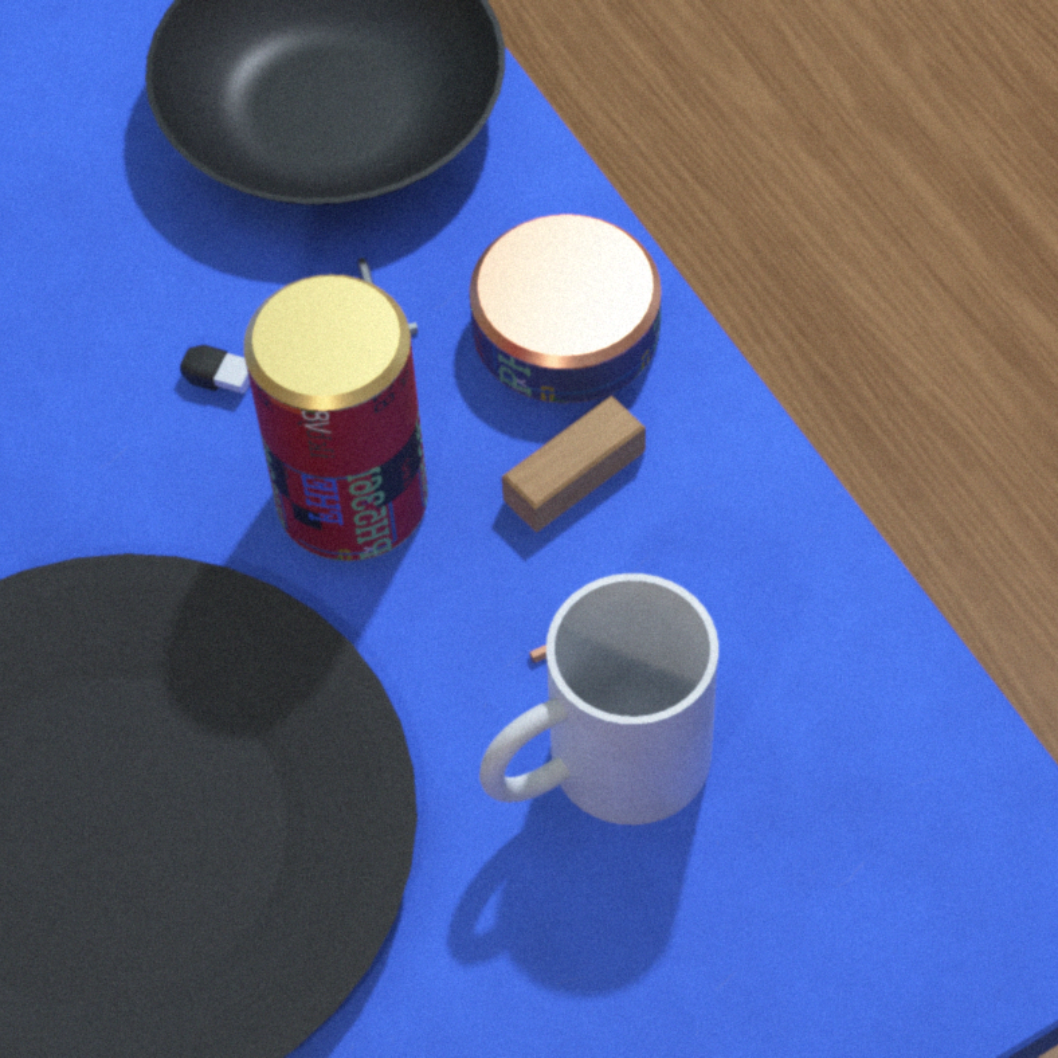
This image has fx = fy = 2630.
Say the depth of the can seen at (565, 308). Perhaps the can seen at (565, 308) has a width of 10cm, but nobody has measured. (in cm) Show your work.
True span ≈ 8.4 cm
Endpoints: (470, 308), (661, 308)
Span in the image = 661 - 470 = 191 px
Distance from the camera = focal length · true span / span in the image = 2630 · 8.4 / 191 = 115.7 cm
